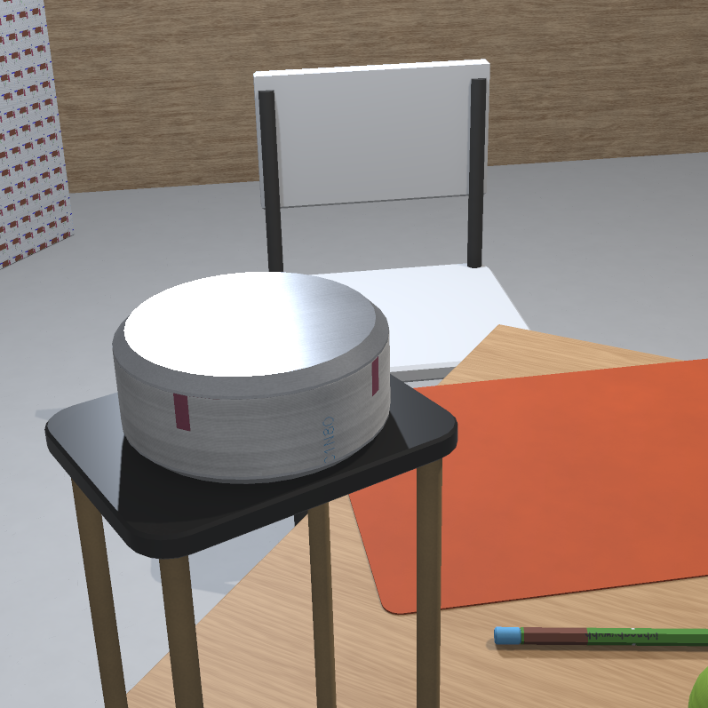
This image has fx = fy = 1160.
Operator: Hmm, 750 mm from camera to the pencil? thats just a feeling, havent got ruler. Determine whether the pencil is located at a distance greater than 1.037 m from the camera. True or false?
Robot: False.
